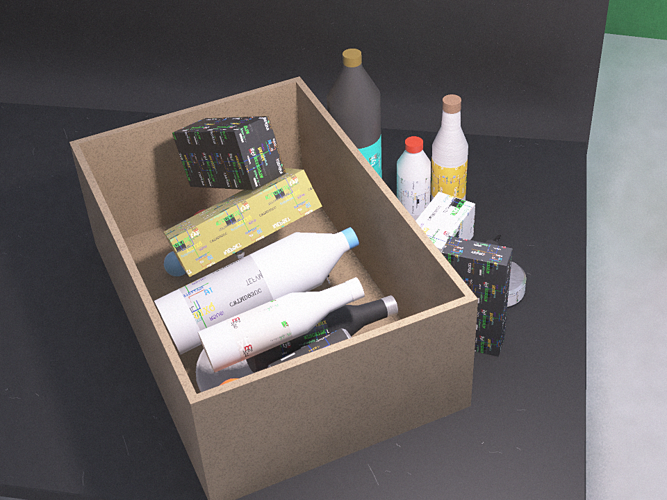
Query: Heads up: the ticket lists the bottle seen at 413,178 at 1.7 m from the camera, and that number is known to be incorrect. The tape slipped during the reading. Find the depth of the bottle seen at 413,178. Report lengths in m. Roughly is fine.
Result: 1.8
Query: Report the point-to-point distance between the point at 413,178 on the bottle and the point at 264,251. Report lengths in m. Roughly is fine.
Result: 0.3
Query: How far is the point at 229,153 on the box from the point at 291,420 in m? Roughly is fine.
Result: 0.4
